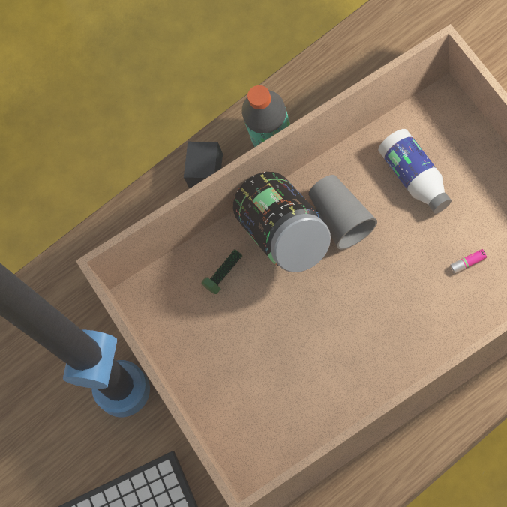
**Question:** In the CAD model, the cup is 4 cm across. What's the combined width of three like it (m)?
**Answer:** Going by the figure you gave, it's 0.12 m.

